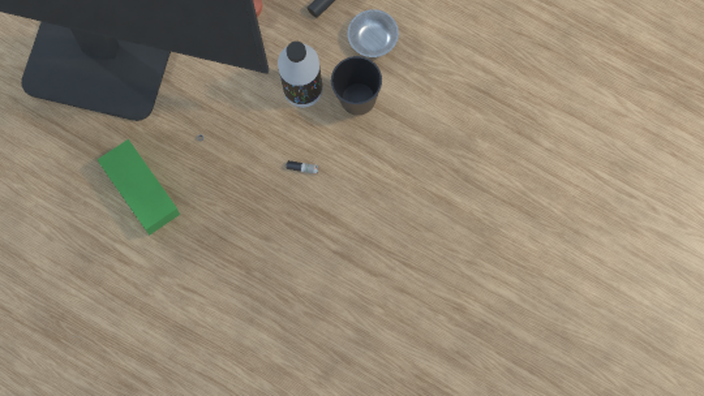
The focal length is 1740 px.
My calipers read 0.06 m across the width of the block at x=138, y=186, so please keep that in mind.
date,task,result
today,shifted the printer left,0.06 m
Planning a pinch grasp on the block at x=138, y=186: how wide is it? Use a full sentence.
The physical width of the block at x=138, y=186 comes out to 0.06 m.

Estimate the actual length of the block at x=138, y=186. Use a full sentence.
The longest visible dimension of the block at x=138, y=186 is 0.16 m.

